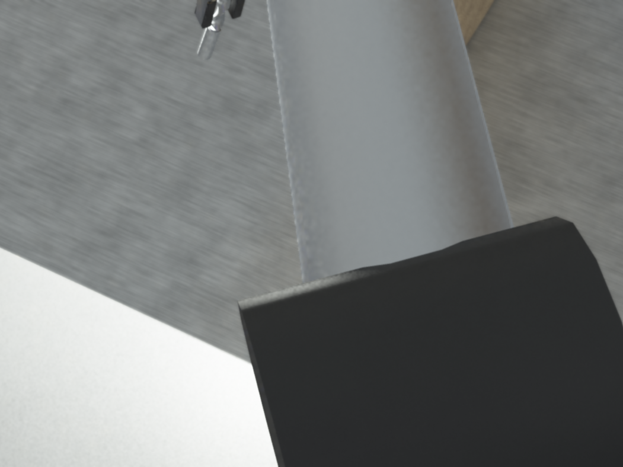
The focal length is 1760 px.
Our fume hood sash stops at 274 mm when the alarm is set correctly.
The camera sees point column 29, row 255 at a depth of 2374 mm.
